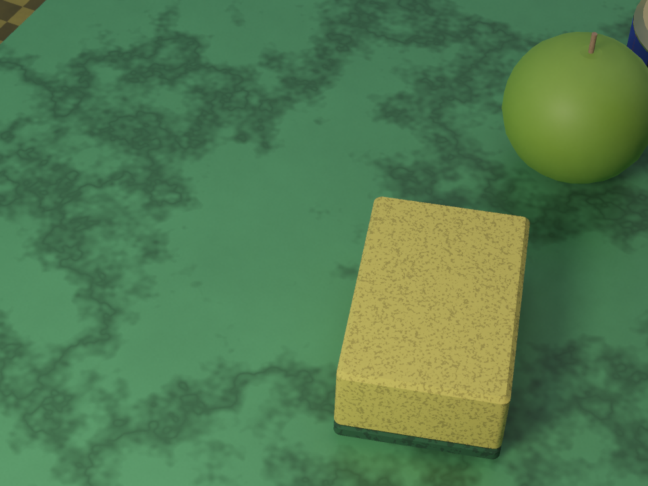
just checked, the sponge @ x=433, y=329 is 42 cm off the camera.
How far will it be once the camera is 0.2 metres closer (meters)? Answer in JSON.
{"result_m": 0.22}
